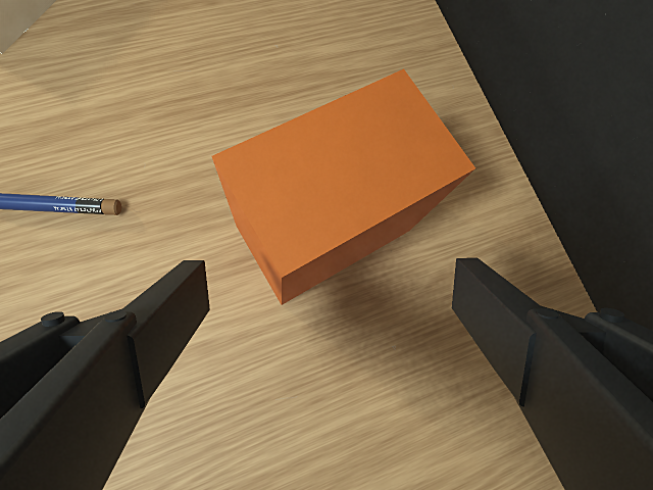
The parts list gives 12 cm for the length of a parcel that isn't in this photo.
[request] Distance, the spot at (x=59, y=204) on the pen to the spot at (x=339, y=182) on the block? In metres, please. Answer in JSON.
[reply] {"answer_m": 0.183}
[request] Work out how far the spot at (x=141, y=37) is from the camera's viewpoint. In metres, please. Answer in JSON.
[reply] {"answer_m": 0.285}
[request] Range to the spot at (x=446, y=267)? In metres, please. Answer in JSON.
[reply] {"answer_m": 0.264}
